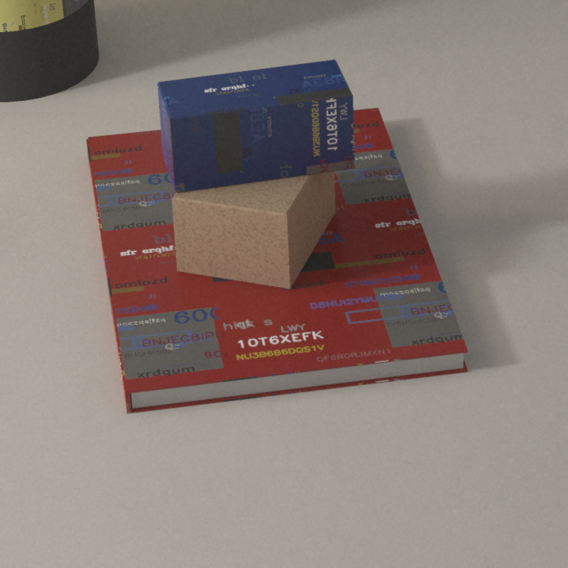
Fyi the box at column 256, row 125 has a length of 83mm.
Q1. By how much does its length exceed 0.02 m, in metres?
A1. 0.063 m

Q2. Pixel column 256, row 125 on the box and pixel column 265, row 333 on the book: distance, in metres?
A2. 0.09 m

